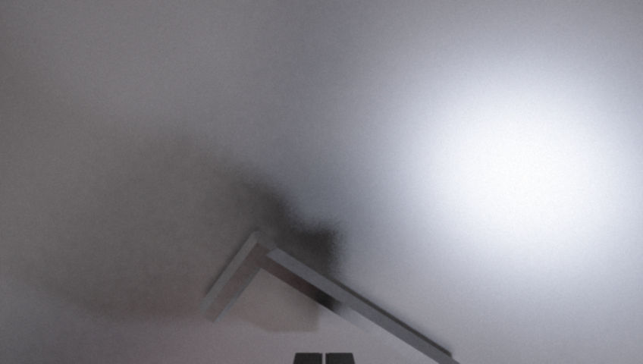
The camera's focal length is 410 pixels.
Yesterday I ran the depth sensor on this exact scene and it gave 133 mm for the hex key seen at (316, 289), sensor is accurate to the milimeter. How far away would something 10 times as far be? 1330 mm
